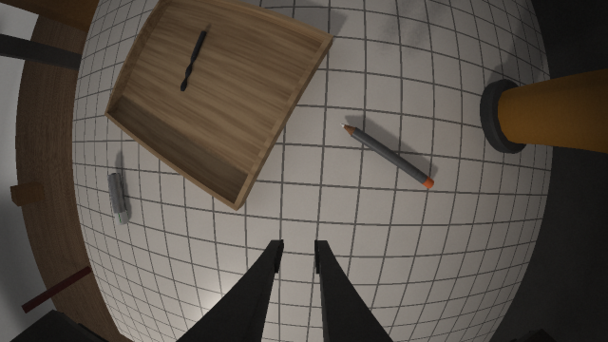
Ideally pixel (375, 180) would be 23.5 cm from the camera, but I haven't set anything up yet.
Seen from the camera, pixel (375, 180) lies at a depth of 21.3 cm.
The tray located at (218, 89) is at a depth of 20.9 cm.
